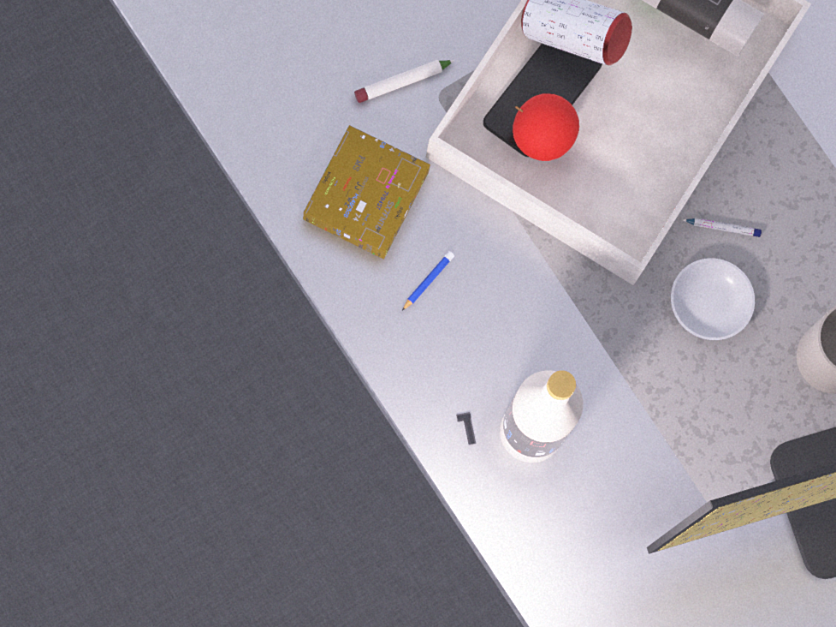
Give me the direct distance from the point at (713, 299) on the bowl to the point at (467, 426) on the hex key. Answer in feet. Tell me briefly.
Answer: That's roughly 1.1 ft.
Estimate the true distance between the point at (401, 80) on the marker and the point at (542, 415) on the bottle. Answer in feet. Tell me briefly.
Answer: They're about 1.7 ft apart.
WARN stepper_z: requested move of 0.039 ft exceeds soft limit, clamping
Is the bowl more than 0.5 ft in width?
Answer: No.
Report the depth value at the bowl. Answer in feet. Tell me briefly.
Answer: That's 8.9 ft.
